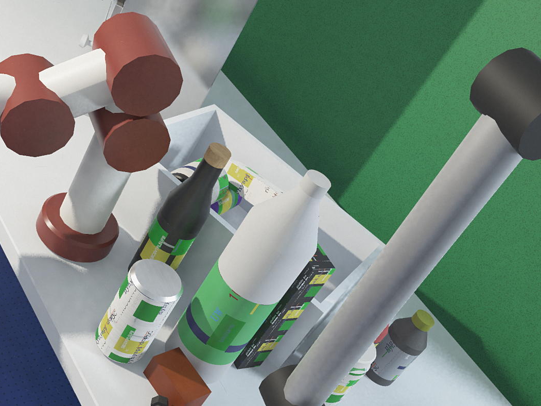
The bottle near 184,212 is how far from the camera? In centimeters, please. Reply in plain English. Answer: The distance from the camera to the bottle near 184,212 is 88.5 cm.
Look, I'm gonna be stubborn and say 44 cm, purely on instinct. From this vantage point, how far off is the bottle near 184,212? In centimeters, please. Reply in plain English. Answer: The depth at the bottle near 184,212 is 88.5 cm.
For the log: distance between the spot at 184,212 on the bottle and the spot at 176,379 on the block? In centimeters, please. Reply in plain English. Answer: Between the spot at 184,212 on the bottle and the spot at 176,379 on the block, the distance is 20.6 cm.
